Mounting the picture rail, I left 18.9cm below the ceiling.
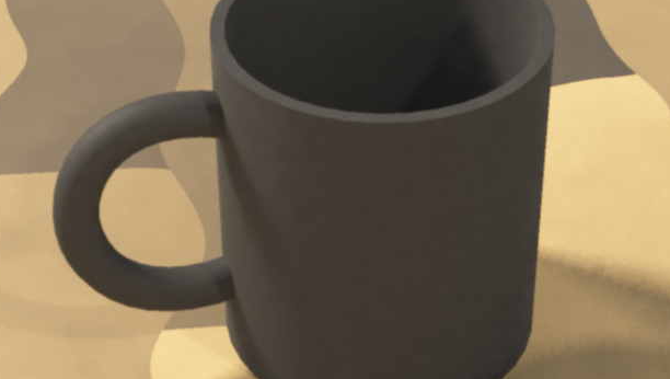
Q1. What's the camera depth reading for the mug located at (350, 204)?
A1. I'd estimate 35.3cm.

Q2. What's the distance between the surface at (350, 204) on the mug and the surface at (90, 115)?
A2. Just about 14.9cm.

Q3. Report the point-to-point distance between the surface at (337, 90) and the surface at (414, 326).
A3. Straight line: 7cm.

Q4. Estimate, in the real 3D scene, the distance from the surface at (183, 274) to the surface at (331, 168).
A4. Around 5.7cm, point to point.

